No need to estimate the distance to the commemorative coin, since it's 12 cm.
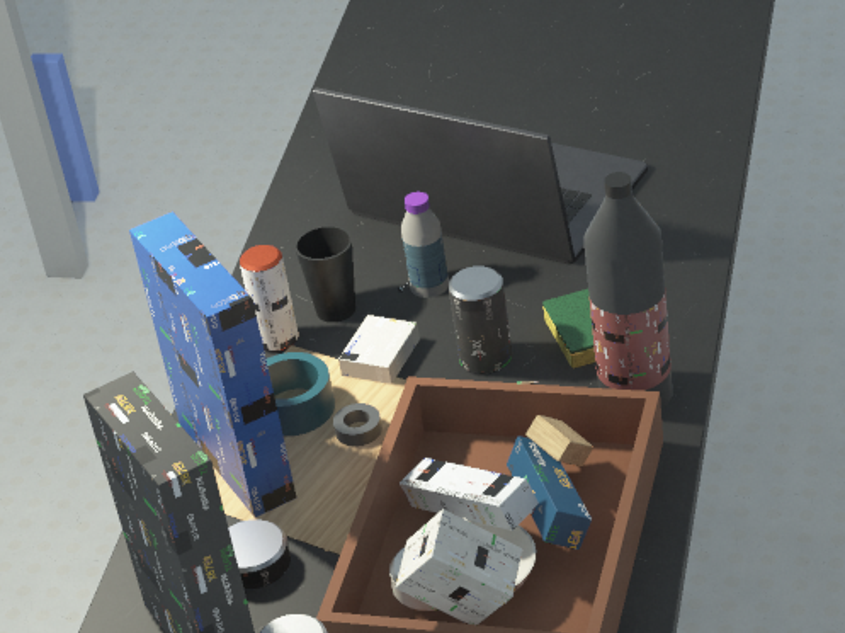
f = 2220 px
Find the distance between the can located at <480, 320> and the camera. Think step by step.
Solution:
Physical size ≈ 6.2 cm
Endpoints: (455, 323), (505, 316)
Size in the image = √((505 - 455)² + (323 - 316)²) = 50 px
Depth = focal length · physical size / size in the image = 2220 · 6.2 / 50 = 275.3 cm
